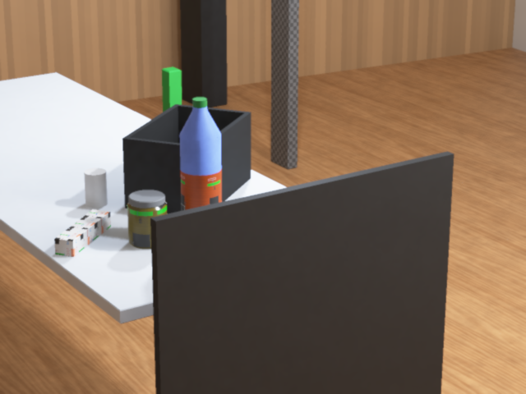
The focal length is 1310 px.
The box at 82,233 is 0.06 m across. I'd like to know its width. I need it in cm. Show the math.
True size = 6.0 cm (from the question)
So the width is 6.0 cm.
